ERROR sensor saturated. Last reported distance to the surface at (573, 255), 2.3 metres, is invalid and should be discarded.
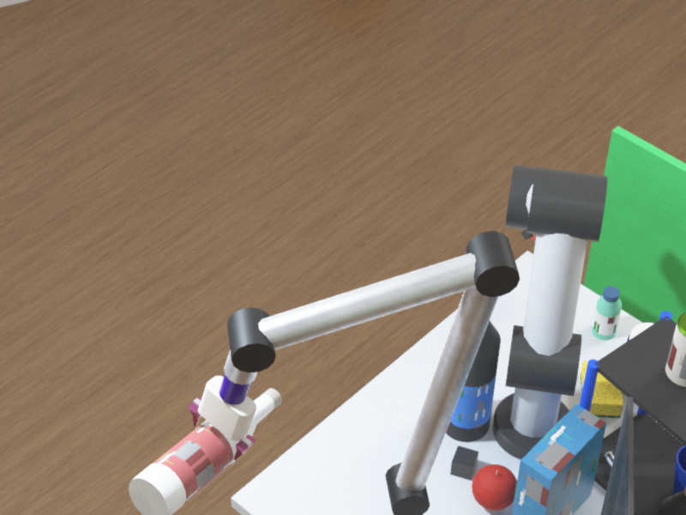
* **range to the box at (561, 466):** 2.5 metres
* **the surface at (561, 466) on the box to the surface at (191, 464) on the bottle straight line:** 0.62 metres
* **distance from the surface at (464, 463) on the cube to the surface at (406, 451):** 0.3 metres
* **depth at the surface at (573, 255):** 2.54 metres
